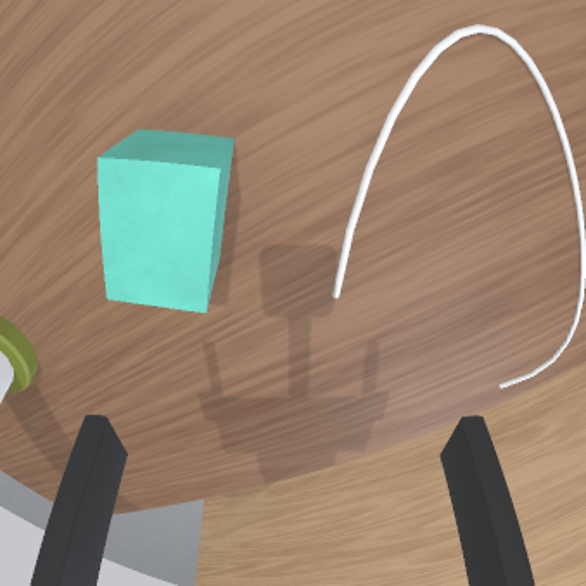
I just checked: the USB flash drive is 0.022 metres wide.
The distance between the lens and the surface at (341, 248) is 0.24 metres.
